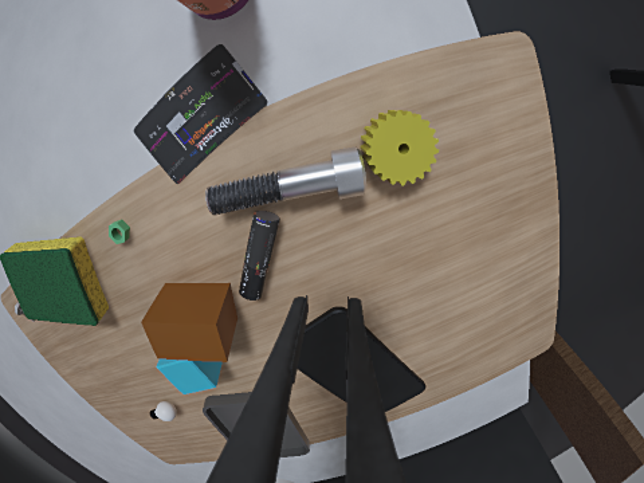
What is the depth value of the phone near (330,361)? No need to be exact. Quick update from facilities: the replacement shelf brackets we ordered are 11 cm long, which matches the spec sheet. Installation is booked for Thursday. 27 cm.
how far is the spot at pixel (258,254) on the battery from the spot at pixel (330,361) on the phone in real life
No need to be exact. 13 cm.
